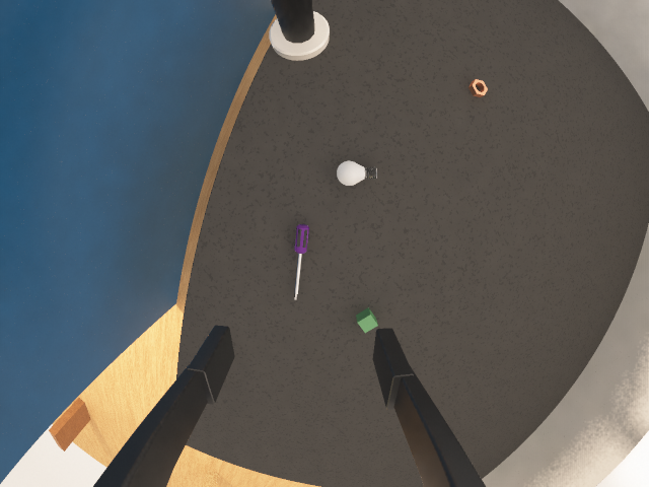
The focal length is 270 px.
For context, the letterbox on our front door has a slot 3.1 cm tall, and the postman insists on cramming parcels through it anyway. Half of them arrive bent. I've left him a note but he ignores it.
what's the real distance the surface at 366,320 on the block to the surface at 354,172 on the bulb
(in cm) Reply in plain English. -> It comes to 22 cm.
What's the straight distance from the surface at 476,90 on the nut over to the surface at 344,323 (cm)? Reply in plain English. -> My estimate is 43.3 cm.
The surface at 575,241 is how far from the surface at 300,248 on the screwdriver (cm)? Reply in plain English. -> About 56 cm.
